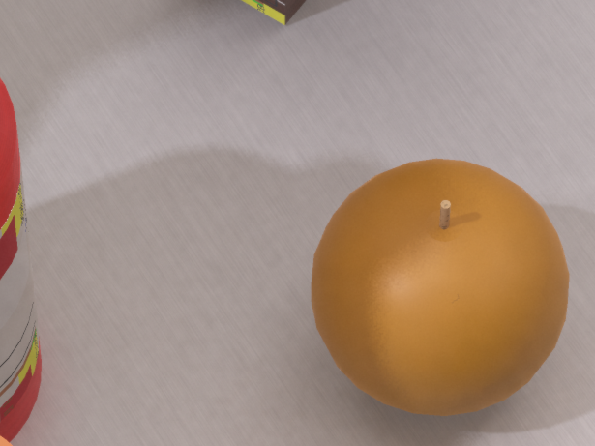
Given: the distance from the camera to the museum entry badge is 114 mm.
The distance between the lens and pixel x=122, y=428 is 1035 mm.
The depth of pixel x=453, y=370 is 995 mm.
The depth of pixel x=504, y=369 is 1000 mm.
